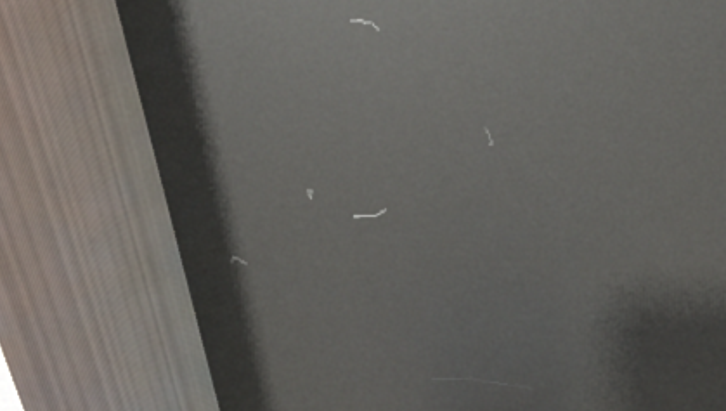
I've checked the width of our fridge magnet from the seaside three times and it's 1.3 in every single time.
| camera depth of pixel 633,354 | 5.7 in. |
